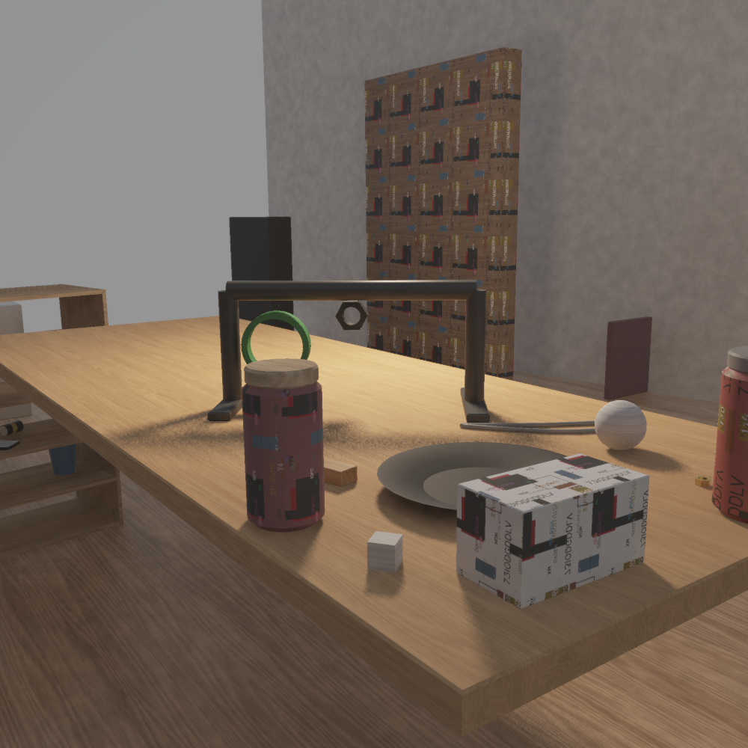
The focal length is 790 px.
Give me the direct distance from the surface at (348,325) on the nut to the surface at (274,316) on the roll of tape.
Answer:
10.1cm
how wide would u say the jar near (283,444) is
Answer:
6.6cm
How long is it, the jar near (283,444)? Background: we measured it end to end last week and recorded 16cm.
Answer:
16cm
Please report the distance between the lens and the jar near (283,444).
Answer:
71.2cm
